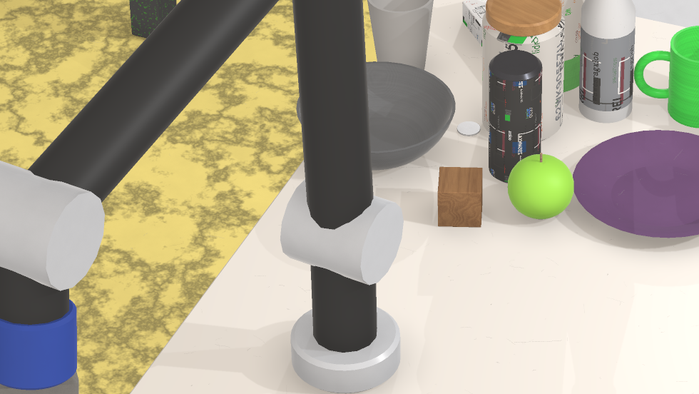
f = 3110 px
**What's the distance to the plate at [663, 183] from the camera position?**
3.15 meters

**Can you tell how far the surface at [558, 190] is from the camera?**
3.08 meters

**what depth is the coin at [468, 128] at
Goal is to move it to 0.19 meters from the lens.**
3.24 meters

